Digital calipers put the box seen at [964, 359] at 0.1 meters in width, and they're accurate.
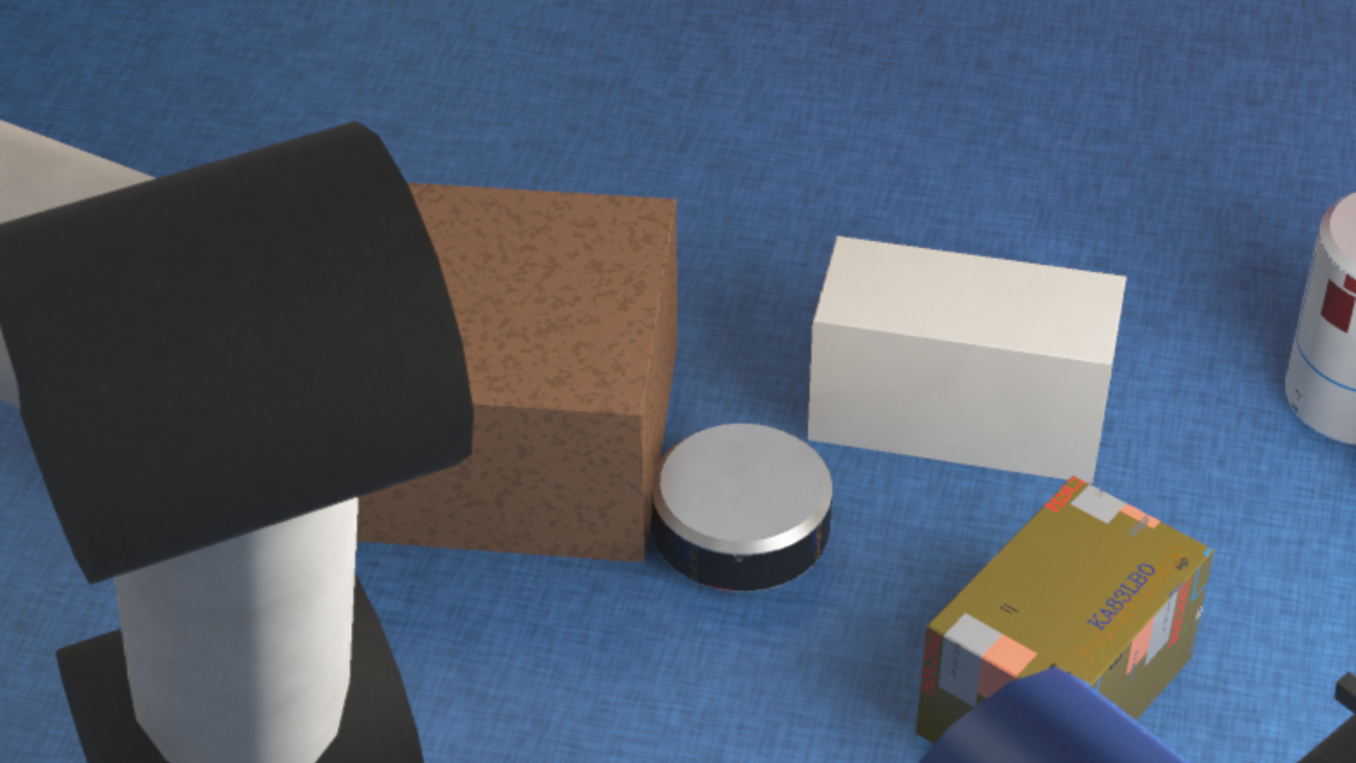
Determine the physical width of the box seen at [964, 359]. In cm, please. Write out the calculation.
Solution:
Actual size = 10.0 cm (from the question)
So the width is 10.0 cm.
